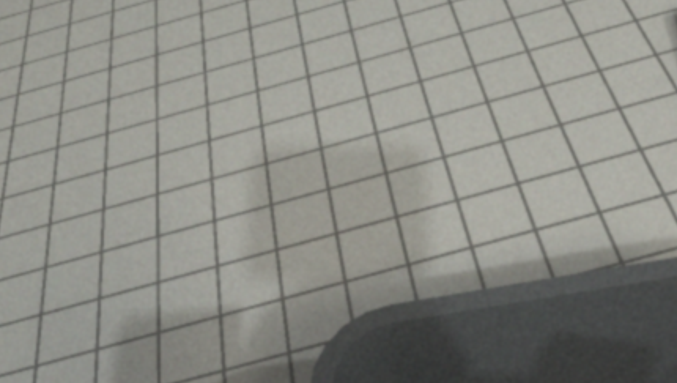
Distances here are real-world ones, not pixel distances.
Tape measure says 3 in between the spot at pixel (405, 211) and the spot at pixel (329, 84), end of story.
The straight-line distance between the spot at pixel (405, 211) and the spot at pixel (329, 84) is 3 in.
